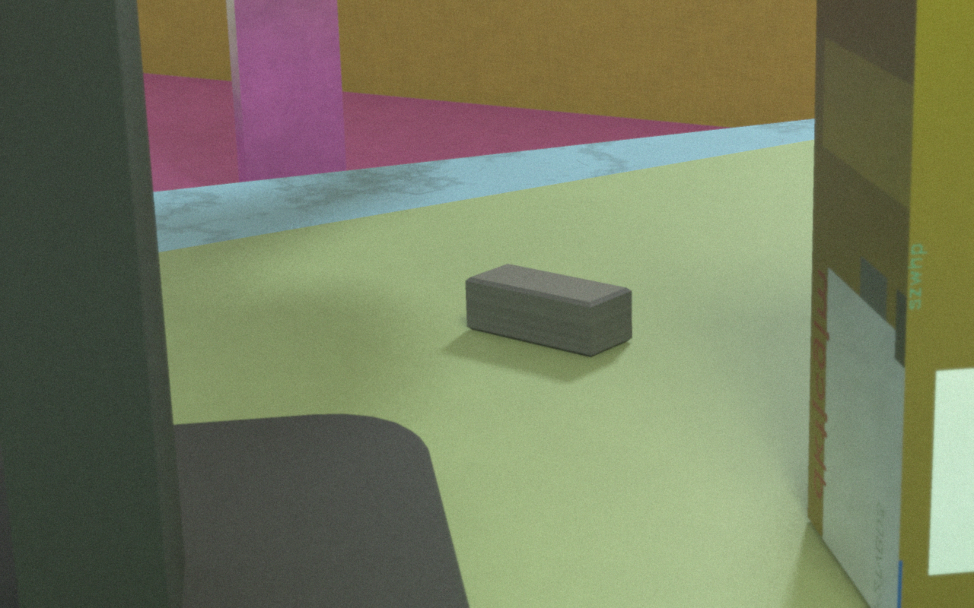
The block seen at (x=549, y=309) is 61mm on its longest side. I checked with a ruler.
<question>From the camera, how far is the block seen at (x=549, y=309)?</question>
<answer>657mm</answer>
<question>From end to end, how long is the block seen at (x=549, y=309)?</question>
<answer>61mm</answer>
